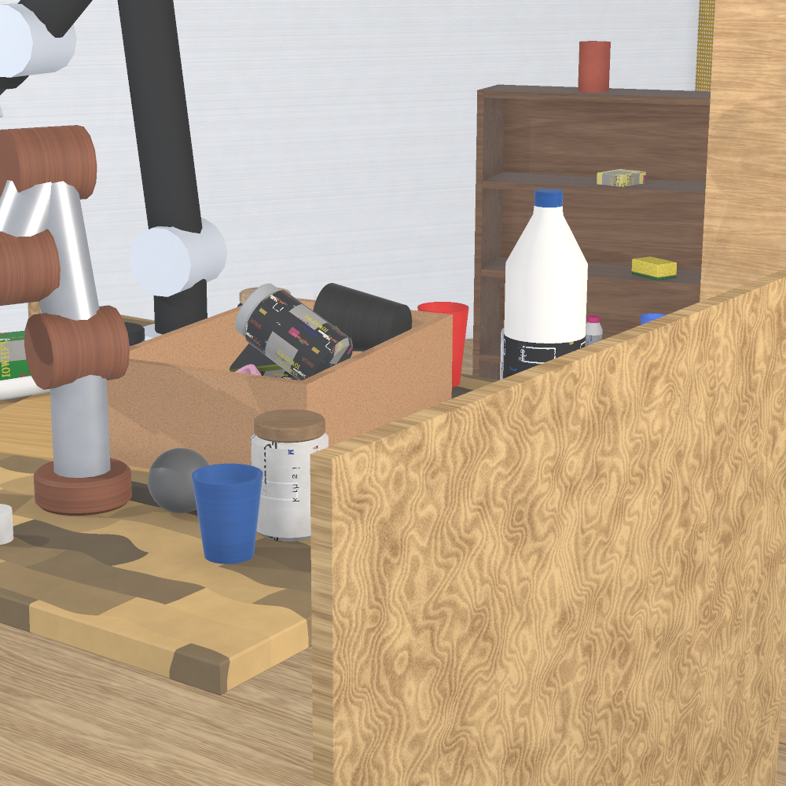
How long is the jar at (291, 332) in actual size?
close to 0.4 feet
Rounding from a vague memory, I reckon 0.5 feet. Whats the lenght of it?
That's around 0.4 feet.
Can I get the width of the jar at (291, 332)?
Roughly 0.2 feet.
